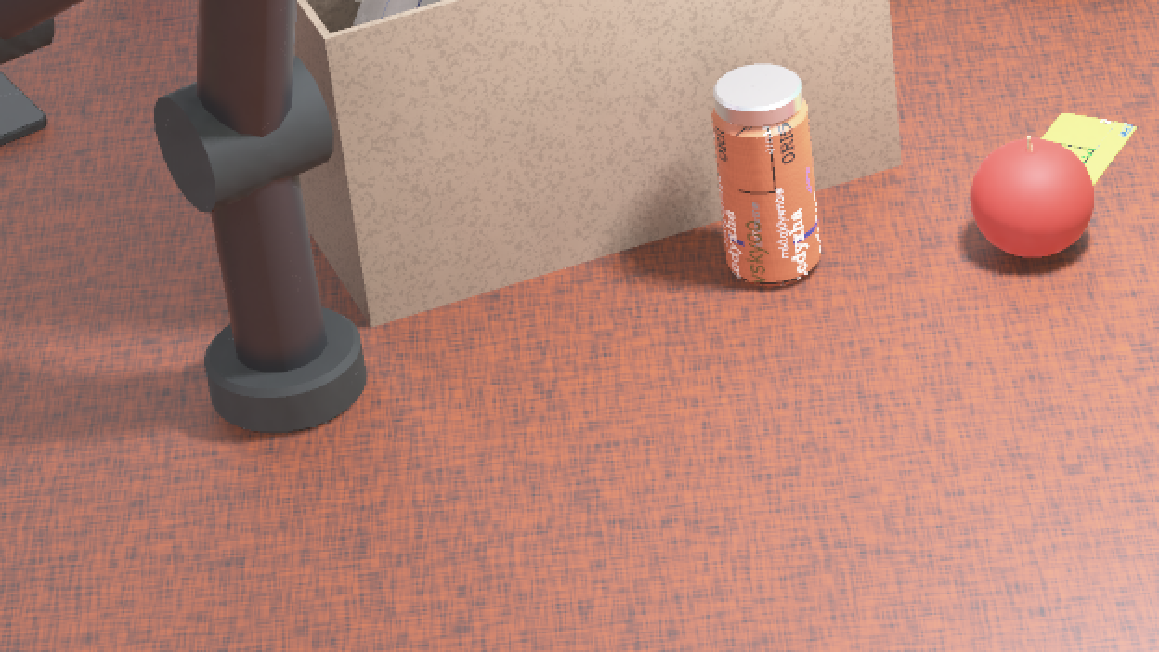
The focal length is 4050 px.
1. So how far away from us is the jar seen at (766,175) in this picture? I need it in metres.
2.57 m
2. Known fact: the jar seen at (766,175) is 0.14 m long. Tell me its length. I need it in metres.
0.14 m
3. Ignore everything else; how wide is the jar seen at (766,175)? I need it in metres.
0.06 m
